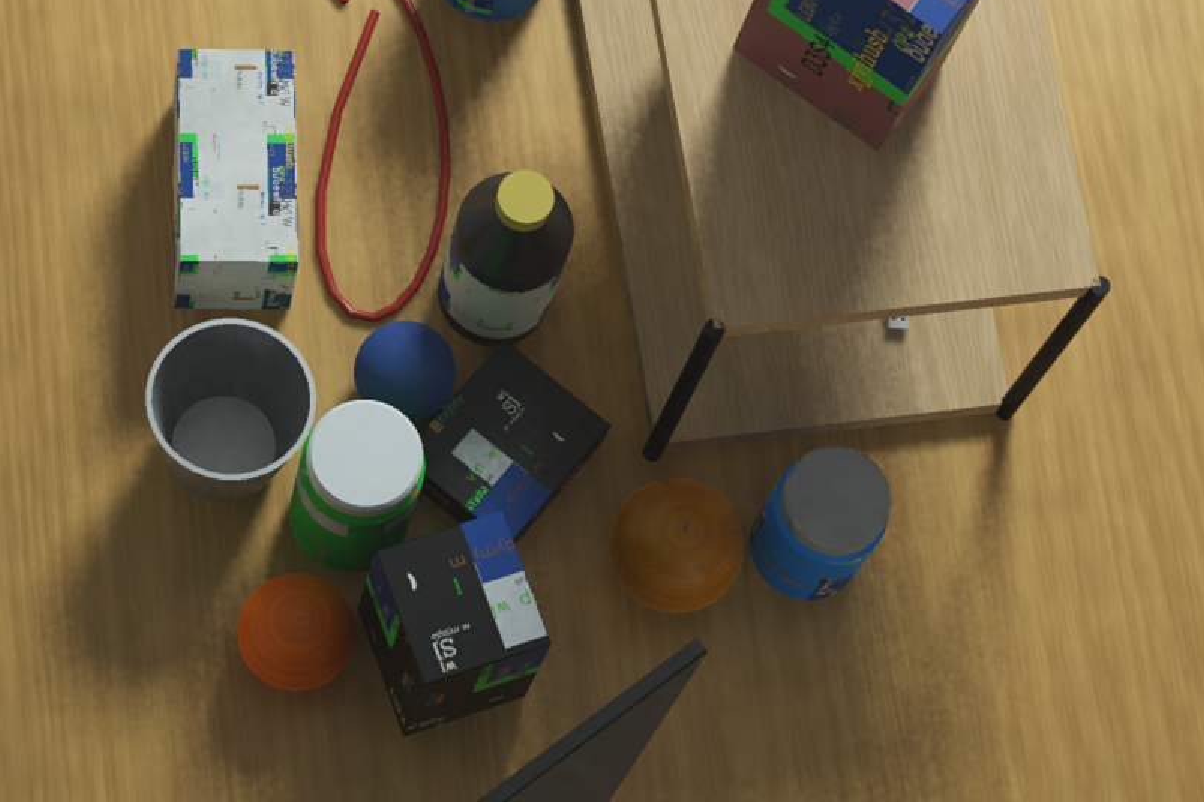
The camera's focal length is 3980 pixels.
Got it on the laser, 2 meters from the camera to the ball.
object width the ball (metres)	0.05
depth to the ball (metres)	2
